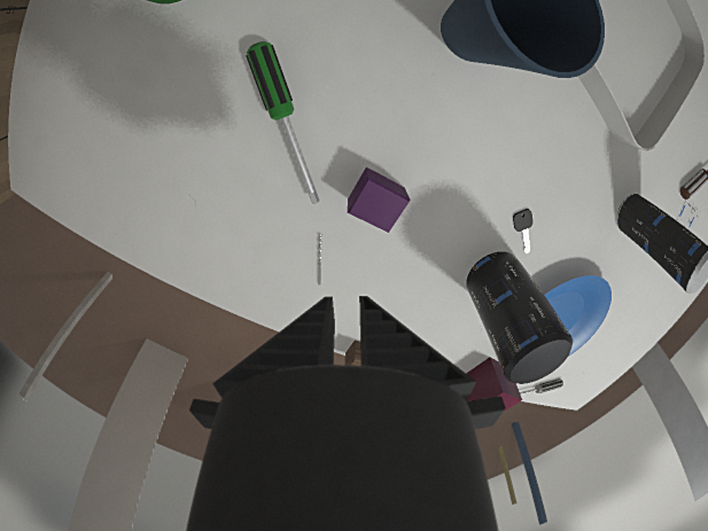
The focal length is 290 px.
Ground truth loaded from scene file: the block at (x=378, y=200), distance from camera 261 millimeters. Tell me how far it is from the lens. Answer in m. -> 0.261 m
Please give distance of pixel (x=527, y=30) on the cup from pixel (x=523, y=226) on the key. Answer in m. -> 0.228 m
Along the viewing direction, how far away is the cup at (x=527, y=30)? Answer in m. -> 0.155 m
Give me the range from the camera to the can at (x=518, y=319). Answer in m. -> 0.249 m
